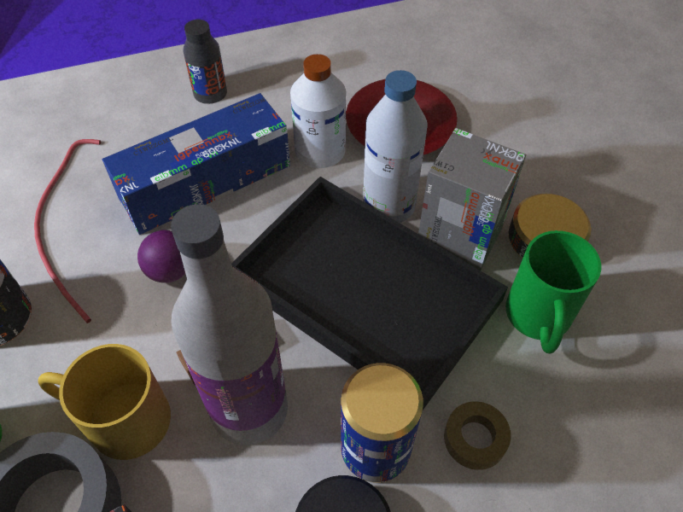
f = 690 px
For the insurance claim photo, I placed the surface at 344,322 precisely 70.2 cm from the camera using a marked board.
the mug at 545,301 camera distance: 63.8 cm
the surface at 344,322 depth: 70.2 cm
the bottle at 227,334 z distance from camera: 47.3 cm
